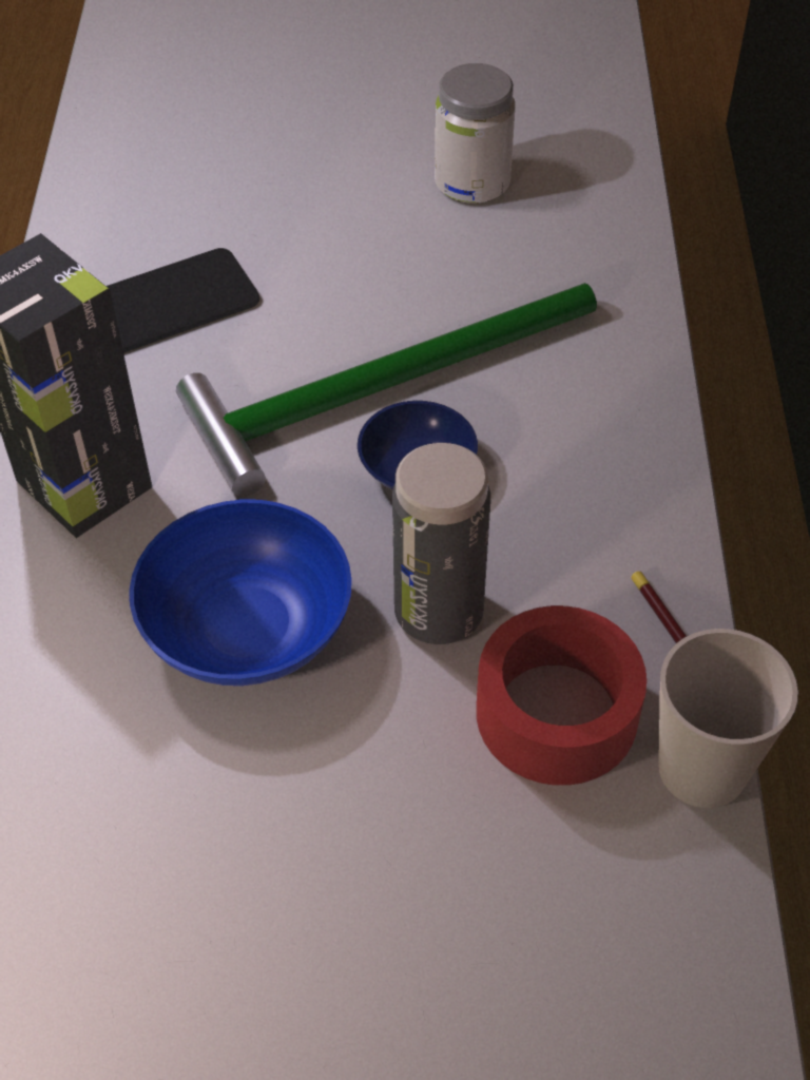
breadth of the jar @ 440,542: 2.3 inches
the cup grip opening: 3 inches
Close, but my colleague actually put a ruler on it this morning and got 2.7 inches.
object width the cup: 2.7 inches
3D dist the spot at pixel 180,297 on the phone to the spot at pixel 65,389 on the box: 9.5 inches
